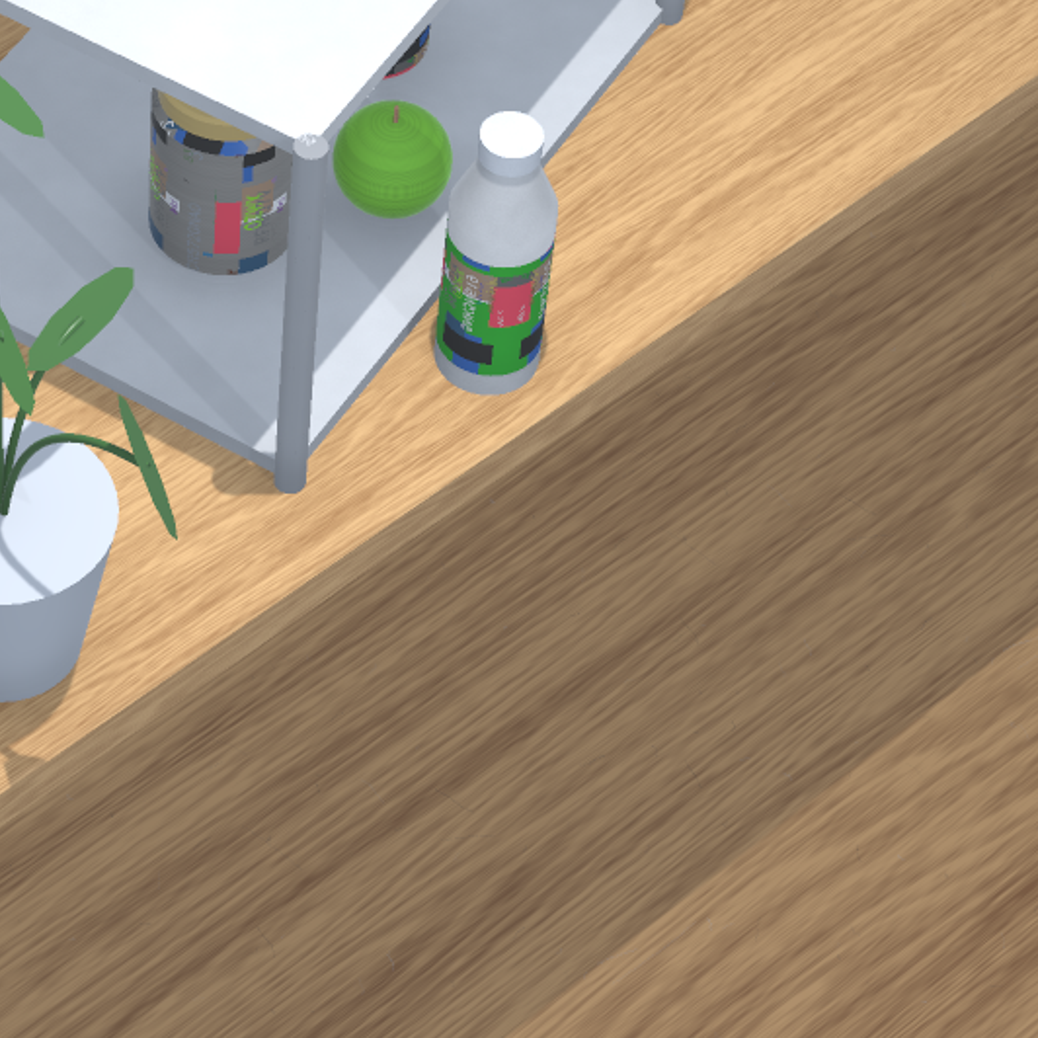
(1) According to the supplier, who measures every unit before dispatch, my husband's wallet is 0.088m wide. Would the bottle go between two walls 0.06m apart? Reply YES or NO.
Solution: YES.
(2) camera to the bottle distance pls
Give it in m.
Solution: 2.03m.
